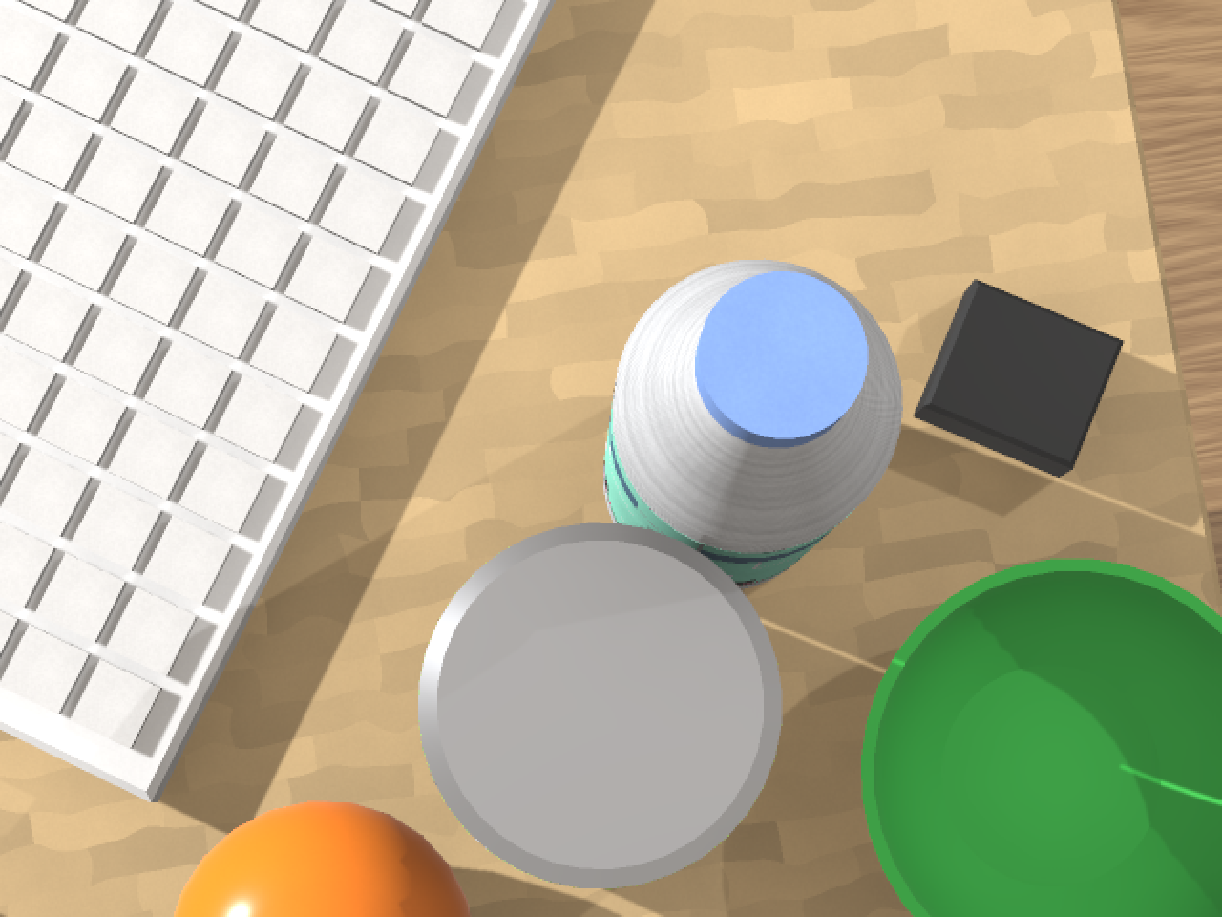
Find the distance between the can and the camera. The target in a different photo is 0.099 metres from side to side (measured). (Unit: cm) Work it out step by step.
True span ≈ 7.3 cm
Opposite edges: (419, 705), (779, 705)
Apparent span = 779 - 419 = 360 px
Focal length ≈ 2470 px
Depth = focal length · true span / apparent span = 2470 · 7.3 / 360 = 50.1 cm
